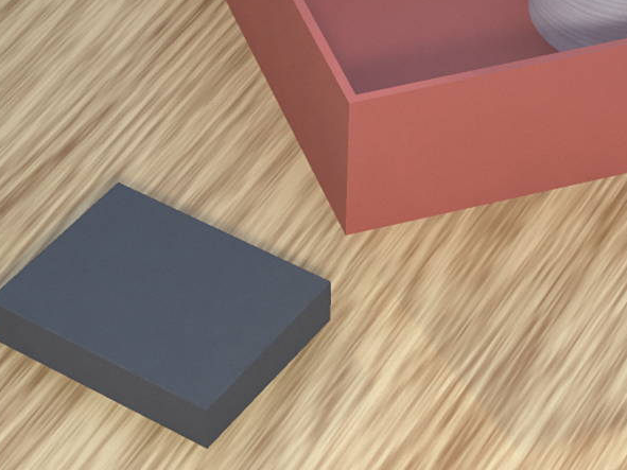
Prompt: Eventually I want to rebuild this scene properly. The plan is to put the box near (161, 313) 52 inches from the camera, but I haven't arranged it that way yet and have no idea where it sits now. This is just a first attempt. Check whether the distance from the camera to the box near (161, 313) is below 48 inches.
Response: yes

